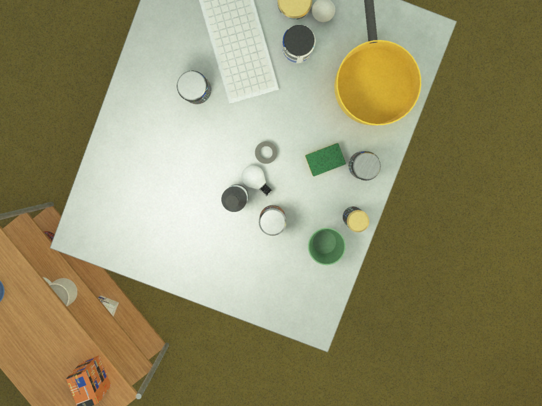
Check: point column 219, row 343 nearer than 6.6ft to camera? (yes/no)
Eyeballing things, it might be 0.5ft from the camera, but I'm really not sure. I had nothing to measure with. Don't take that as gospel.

No.

